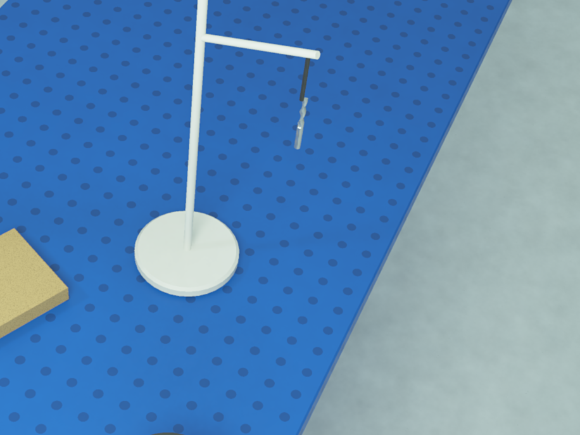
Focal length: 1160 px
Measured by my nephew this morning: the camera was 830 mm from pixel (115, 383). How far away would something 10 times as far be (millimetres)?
8300
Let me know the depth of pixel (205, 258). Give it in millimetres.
900
